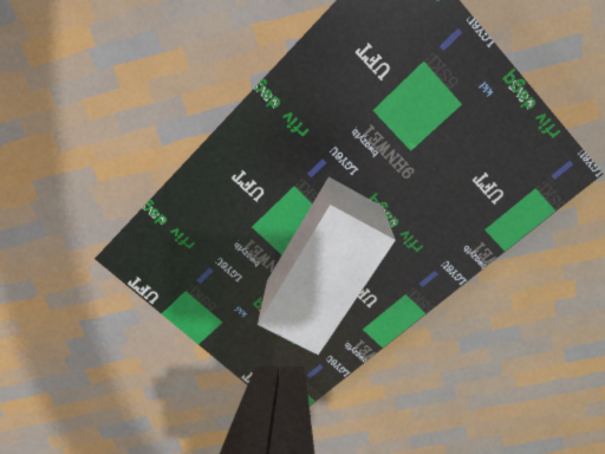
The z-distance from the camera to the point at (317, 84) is 10 inches.
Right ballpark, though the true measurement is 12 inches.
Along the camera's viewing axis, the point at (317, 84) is 12 inches out.
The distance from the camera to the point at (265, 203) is 13 inches.
